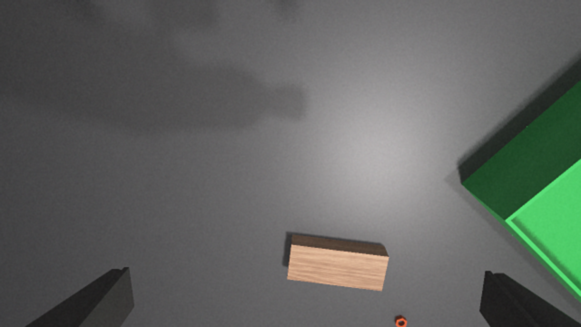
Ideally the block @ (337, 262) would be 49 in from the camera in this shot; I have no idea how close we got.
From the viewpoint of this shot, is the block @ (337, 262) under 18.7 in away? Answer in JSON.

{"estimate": true}

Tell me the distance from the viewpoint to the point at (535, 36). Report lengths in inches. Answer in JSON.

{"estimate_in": 11.2}

